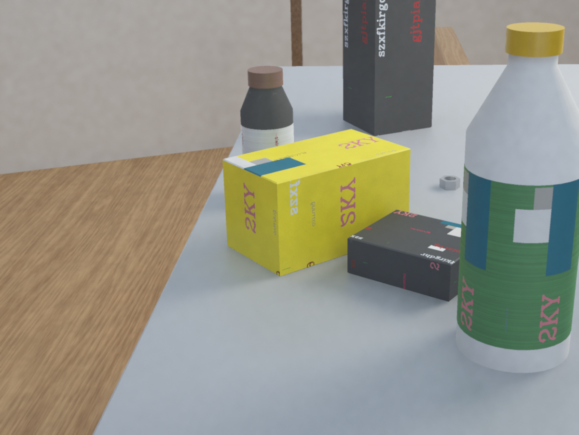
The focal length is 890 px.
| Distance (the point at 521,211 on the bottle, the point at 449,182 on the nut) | 32.1 cm. |
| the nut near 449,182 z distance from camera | 79.6 cm. |
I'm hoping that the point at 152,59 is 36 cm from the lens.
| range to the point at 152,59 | 339.3 cm. |
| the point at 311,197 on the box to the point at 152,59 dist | 287 cm. |
